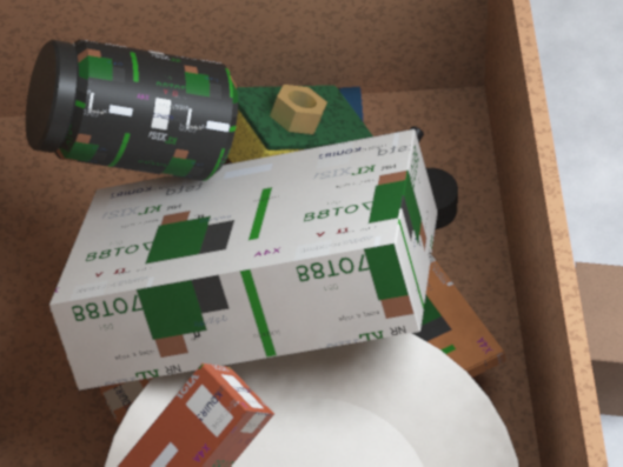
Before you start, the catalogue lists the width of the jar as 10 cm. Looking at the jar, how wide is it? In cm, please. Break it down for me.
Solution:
Real size ≈ 10.0 cm, as given
No estimate is needed, so the answer is 10.0 cm.
